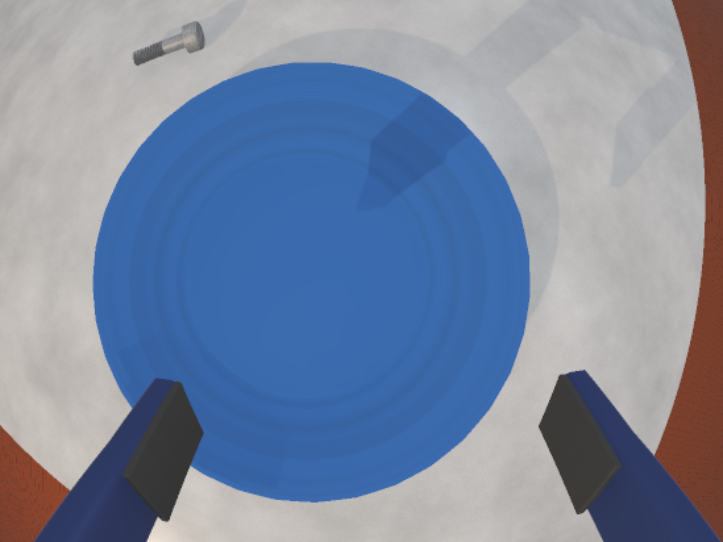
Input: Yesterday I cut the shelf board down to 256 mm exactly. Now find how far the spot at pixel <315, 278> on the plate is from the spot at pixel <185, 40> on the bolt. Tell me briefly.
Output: About 156 mm apart.
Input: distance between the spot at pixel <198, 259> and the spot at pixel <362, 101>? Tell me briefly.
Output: Looks like 105 mm.
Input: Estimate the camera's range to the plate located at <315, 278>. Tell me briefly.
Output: Around 150 mm.
